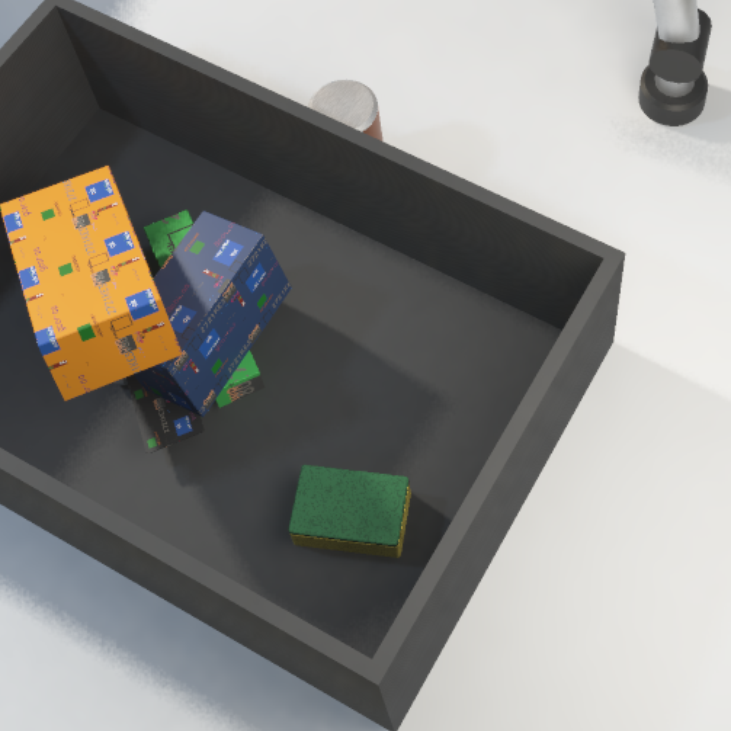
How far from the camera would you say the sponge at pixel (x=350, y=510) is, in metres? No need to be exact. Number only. 1.2
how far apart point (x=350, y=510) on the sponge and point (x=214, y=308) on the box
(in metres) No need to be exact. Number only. 0.2
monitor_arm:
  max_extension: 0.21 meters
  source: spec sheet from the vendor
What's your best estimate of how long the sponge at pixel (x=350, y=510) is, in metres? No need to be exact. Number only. 0.1
